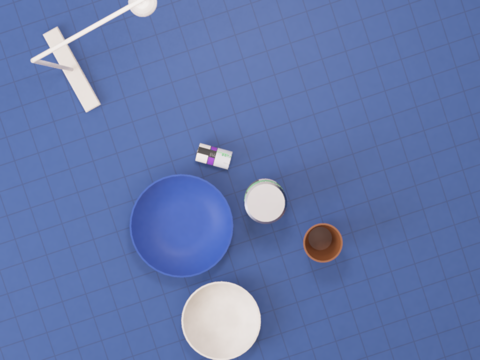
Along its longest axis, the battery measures 0.06 meters.
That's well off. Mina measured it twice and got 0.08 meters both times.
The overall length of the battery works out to 0.08 meters.
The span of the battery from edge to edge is 0.04 meters.
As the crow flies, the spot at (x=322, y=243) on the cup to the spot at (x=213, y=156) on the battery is 0.34 meters.
